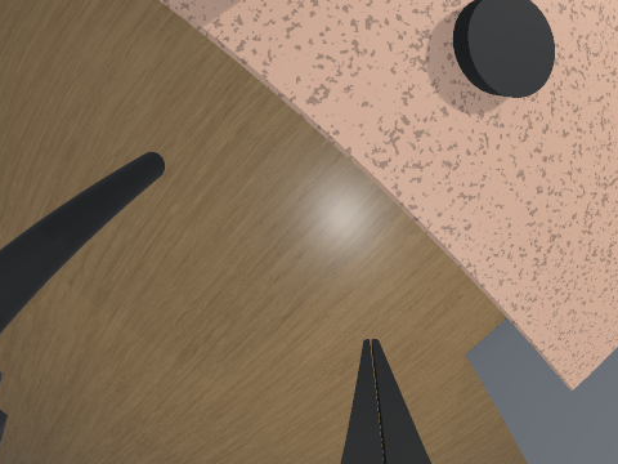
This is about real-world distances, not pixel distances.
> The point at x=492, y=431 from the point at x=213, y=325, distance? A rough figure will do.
About 179 cm.
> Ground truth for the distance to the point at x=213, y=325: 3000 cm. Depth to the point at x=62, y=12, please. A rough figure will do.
82 cm.
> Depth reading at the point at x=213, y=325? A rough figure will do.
About 130 cm, going by the photo. Is 3000 cm a typo?
